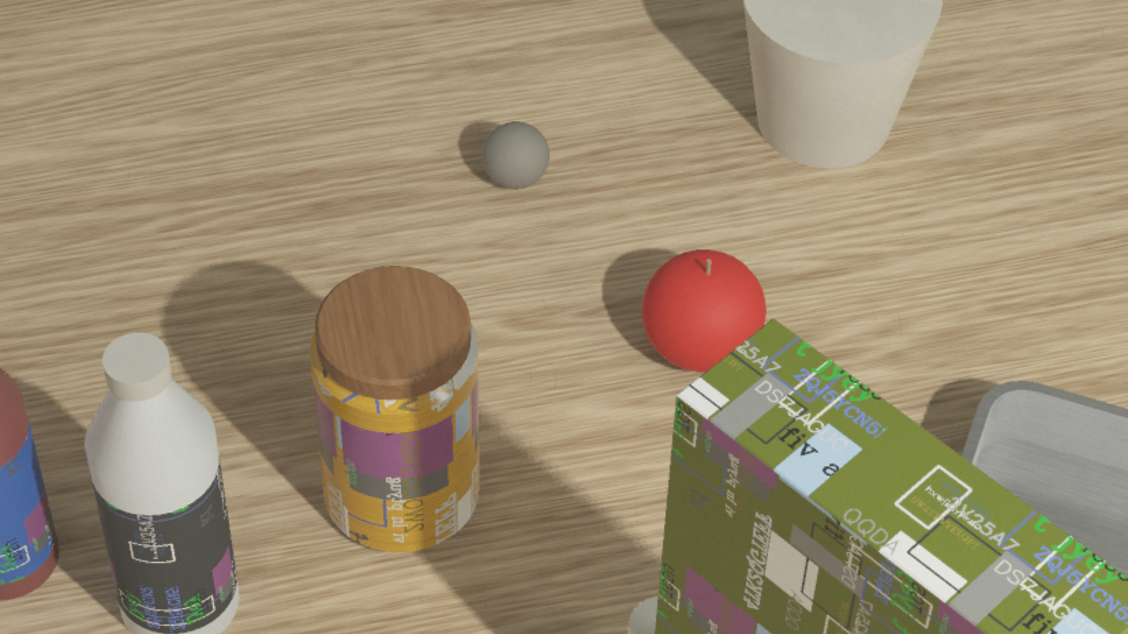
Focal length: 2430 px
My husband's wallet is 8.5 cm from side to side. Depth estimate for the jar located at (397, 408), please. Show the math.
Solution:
Physical size ≈ 8.1 cm
Opposite edges: (316, 409), (478, 408)
Size in the image = sqrt((478 - 316)^2 + (409 - 408)^2) = 162 px
Distance from the camera = focal length * physical size / size in the image = 2430 * 8.1 / 162 = 121.5 cm
